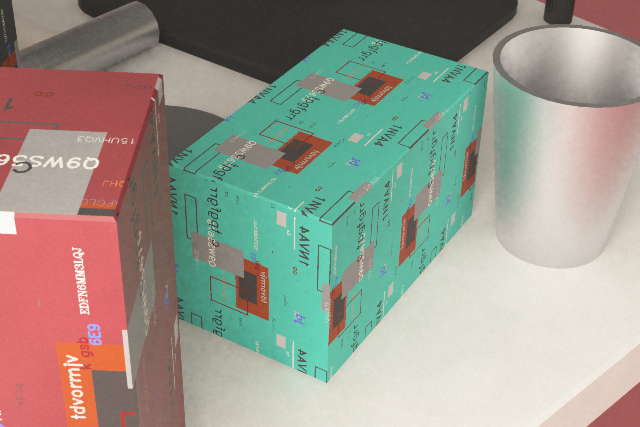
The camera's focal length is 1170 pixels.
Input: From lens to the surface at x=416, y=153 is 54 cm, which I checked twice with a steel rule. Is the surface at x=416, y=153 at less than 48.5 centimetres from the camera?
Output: No.
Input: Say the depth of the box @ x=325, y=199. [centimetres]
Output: 49.7
